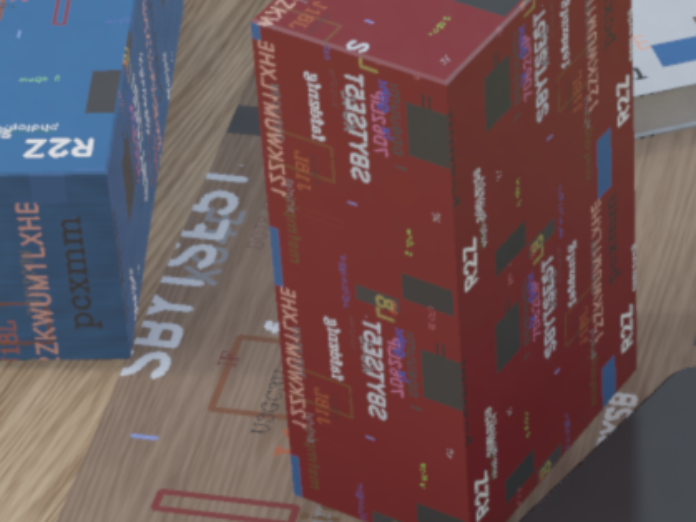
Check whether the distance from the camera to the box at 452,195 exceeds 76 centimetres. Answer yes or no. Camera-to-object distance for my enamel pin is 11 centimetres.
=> Yes.
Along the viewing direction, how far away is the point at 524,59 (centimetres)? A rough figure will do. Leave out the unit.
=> 105
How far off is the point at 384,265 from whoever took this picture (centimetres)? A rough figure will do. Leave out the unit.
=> 107
